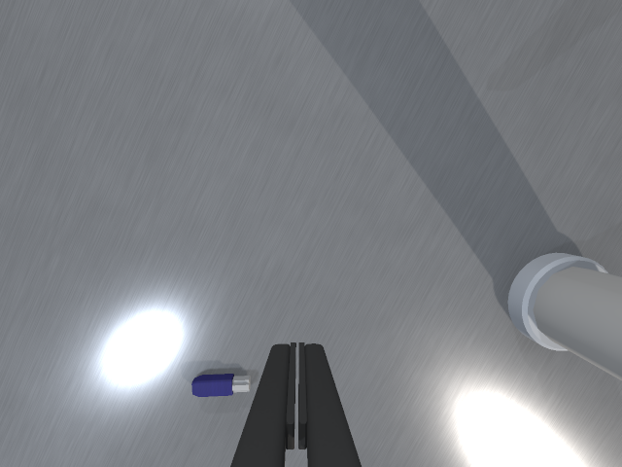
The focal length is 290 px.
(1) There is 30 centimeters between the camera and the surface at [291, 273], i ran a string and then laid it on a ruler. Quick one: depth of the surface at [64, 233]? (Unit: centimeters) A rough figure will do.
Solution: 28 centimeters.
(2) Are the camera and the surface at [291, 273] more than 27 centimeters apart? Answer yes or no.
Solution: Yes.
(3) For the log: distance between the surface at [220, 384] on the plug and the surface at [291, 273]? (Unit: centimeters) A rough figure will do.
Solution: 14 centimeters.
